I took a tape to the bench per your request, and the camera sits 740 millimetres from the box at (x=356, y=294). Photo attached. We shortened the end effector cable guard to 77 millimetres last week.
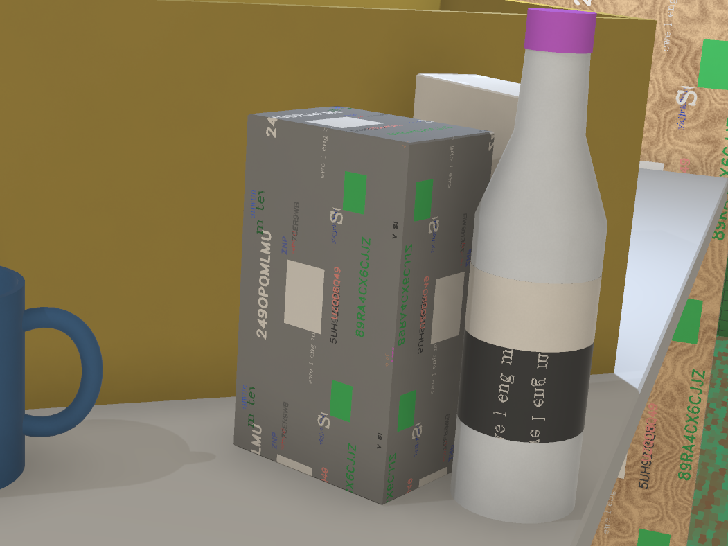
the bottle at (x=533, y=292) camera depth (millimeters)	710
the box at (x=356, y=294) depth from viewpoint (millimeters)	740
